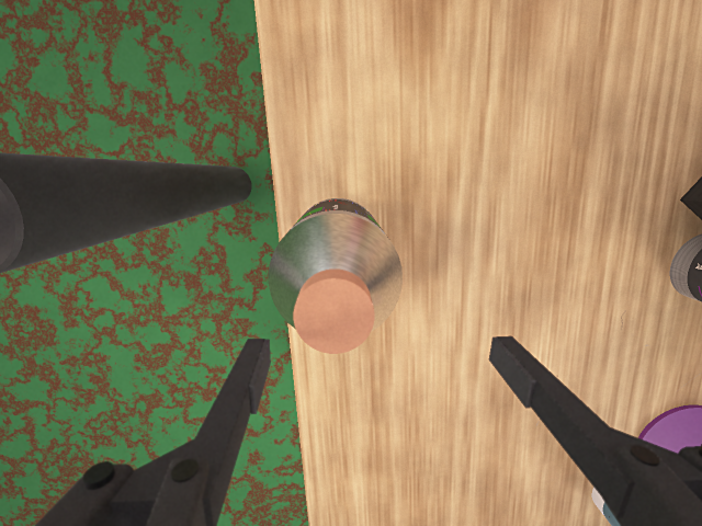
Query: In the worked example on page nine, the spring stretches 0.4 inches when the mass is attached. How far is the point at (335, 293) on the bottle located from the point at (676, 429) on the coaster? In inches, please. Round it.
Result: about 15 inches
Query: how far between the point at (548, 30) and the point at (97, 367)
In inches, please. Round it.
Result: about 48 inches
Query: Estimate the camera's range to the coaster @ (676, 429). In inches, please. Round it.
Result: about 13 inches
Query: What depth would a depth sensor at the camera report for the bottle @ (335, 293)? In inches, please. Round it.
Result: about 5 inches
